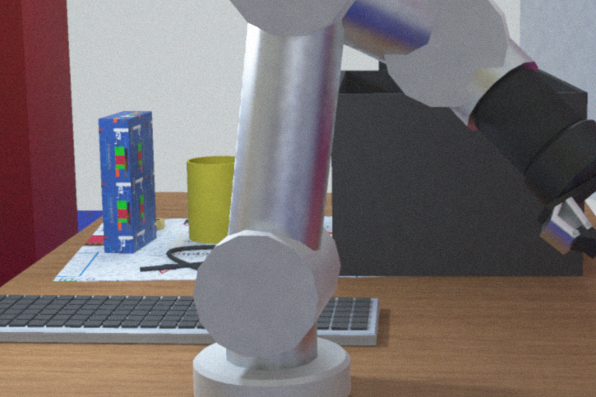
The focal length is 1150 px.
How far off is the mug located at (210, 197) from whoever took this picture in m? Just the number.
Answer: 1.565
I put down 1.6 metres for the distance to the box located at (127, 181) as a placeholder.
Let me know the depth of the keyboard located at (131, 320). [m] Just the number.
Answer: 1.158
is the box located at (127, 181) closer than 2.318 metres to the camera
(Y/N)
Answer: Y
